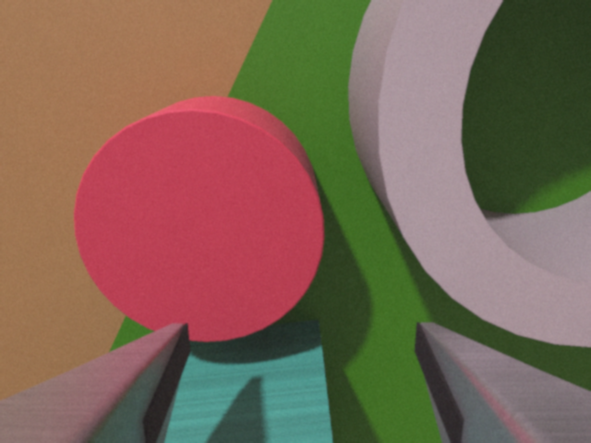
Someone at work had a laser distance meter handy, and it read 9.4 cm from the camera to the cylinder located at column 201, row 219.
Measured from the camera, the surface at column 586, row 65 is 11.1 cm away.
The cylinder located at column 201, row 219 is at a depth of 9.4 cm.
